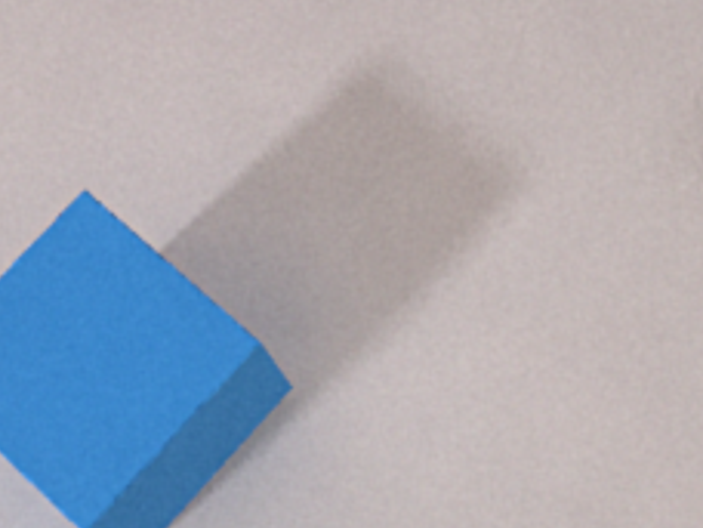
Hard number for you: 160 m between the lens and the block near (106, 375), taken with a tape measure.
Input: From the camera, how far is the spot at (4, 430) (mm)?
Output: 162 mm.
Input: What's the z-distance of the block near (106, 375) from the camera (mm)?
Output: That 160 m doesn't fit this picture. I'd estimate 164 mm.
